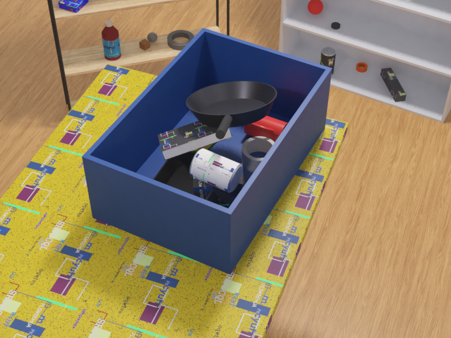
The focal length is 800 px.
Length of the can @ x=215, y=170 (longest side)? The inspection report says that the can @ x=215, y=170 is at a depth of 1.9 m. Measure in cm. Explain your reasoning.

Distance from the camera ≈ 190.0 cm (as stated)
Endpoints: (192, 160), (239, 180)
Span in the image = √((239 − 192)² + (180 − 160)²) = 51 px
Actual span = distance from the camera × span in the image ÷ focal length = 190.0 × 51 ÷ 800 = 12.1 cm
